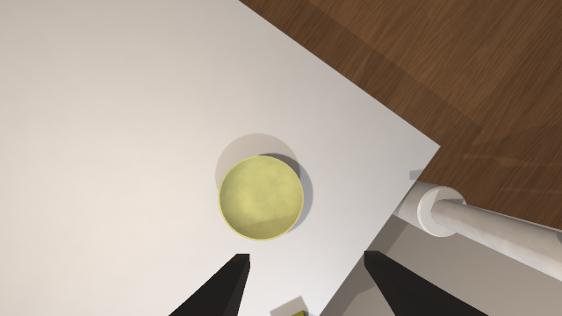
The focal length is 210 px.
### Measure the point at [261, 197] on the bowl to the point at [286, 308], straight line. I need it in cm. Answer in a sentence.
In the real scene, the point at [261, 197] on the bowl and the point at [286, 308] are separated by 21.1 centimeters, point to point.

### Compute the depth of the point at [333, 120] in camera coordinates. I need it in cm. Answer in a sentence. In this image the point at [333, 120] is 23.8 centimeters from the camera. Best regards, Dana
The distance between the lens and the point at [333, 120] is 23.8 centimeters.

